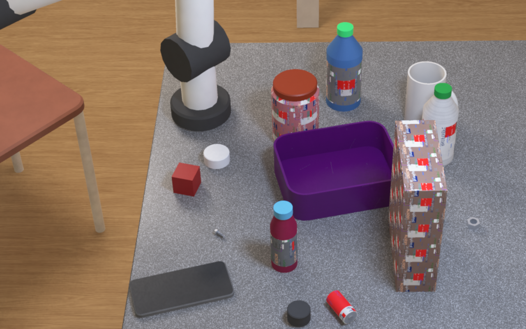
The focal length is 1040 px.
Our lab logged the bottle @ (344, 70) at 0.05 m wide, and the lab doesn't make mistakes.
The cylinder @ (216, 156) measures 0.04 m across.
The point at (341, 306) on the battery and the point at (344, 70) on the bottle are 0.39 m apart.
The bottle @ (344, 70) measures 0.05 m across.
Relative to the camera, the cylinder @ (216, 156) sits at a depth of 1.42 m.
